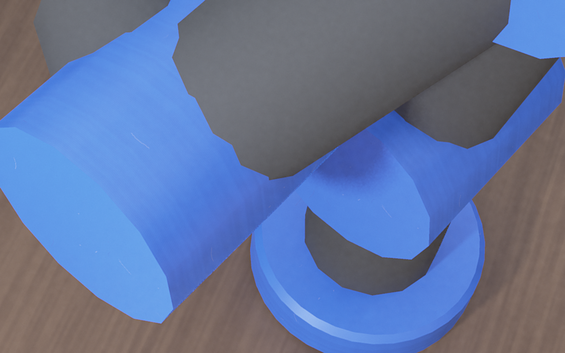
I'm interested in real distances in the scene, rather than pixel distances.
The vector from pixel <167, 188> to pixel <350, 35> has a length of 9 centimeters.
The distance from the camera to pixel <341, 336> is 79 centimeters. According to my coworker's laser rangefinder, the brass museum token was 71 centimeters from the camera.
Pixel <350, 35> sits 52 centimeters from the camera.
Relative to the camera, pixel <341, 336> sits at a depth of 79 centimeters.
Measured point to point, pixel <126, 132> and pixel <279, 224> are 29 centimeters apart.
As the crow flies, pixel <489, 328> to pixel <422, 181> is 21 centimeters.
